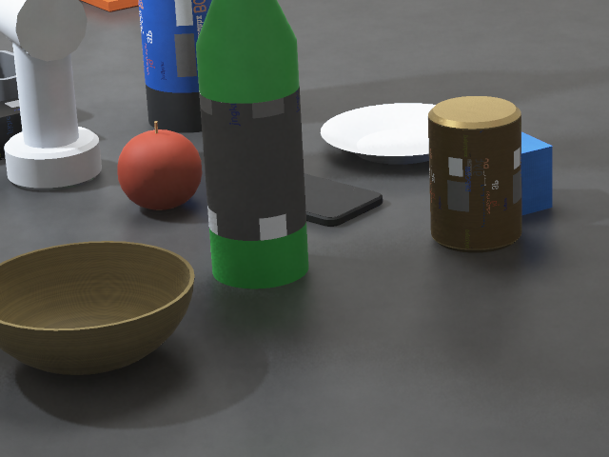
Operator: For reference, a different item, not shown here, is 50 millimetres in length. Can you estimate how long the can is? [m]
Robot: Along its longest axis, the can measures 0.13 meters.
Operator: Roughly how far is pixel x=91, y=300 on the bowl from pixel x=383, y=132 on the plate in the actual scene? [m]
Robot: The straight-line distance between pixel x=91, y=300 on the bowl and pixel x=383, y=132 on the plate is 0.45 meters.
